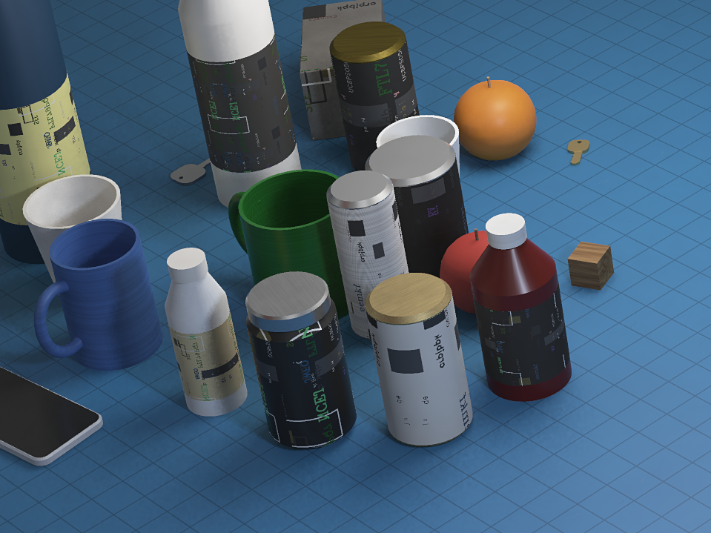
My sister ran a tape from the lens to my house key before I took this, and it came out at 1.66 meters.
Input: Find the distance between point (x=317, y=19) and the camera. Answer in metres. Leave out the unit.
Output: 3.02
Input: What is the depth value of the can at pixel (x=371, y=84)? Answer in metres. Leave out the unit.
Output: 2.86
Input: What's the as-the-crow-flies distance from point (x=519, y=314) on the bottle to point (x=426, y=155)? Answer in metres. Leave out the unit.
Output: 0.21
